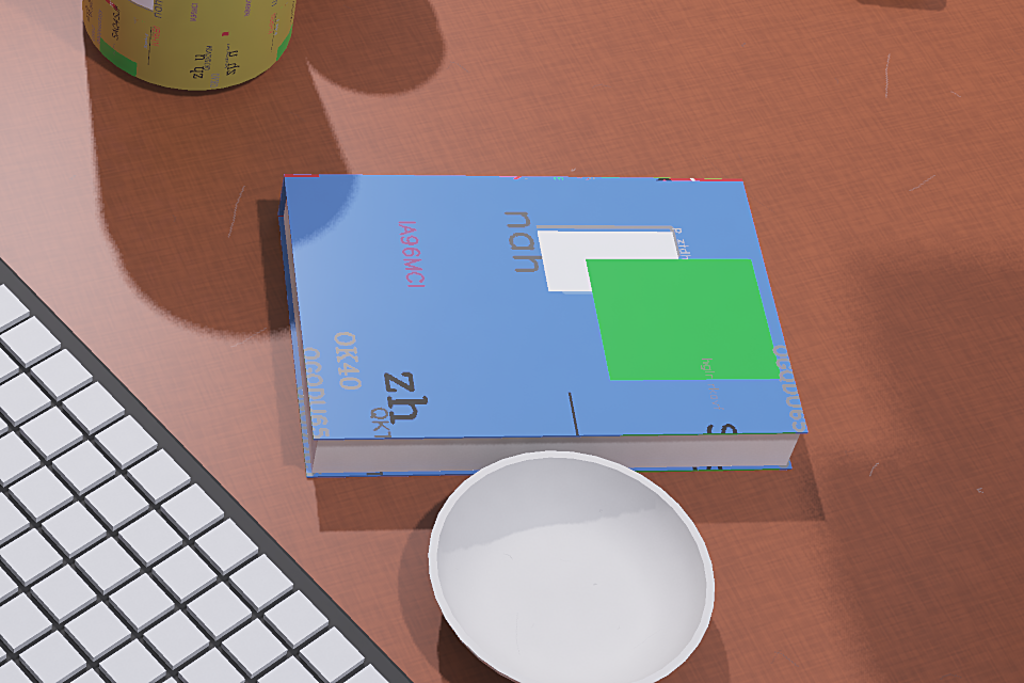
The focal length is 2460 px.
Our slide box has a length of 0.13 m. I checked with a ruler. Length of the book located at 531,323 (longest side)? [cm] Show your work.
Depth ≈ 96.1 cm
Edges: (290, 326), (777, 318)
Size in pixels = √((777 − 290)² + (326 − 318)²) = 487 px
Physical size = depth × size in pixels / focal length = 96.1 × 487 / 2460 = 19.0 cm
